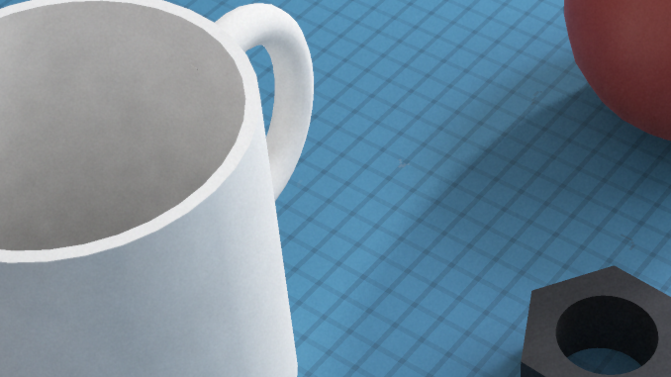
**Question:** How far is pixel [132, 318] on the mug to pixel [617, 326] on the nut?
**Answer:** Roughly 129 millimetres

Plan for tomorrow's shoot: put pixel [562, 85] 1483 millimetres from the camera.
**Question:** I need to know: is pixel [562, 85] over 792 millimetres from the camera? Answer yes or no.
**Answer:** No

